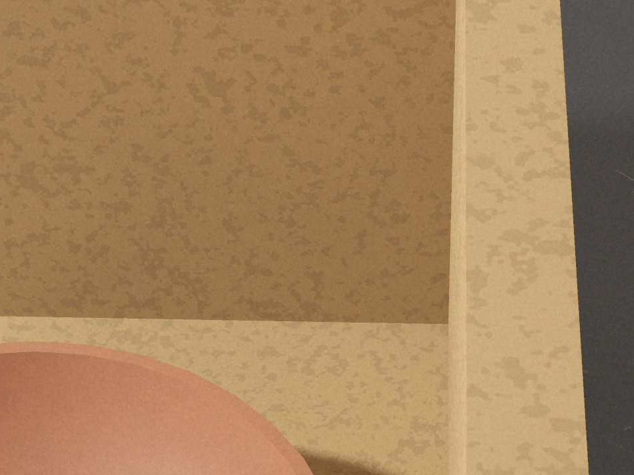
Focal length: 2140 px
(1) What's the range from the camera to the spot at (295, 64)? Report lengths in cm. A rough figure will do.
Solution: roughly 45 centimeters
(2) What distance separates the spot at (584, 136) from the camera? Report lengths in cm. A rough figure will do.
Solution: roughly 55 centimeters
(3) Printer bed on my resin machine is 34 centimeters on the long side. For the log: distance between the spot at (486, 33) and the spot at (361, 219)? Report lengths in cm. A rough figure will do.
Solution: roughly 18 centimeters
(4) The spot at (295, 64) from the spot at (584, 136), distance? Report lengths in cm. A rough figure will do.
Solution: roughly 13 centimeters
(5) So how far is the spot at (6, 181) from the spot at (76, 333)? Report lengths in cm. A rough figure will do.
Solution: roughly 4 centimeters
